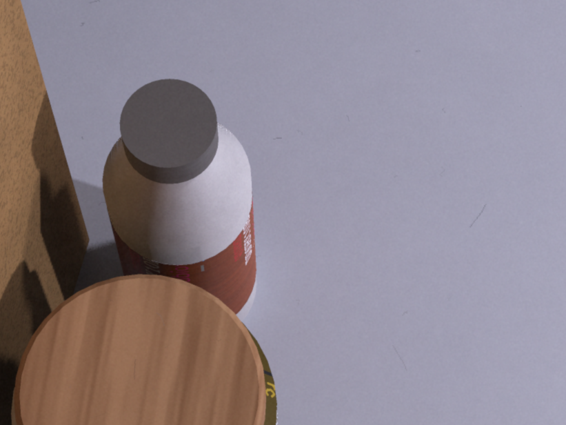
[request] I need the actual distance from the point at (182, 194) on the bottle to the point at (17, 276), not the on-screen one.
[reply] ~66 mm
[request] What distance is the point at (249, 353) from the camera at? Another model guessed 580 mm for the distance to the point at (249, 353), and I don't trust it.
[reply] ~571 mm
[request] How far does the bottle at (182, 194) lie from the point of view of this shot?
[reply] ~583 mm
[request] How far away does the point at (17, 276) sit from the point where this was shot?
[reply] ~606 mm
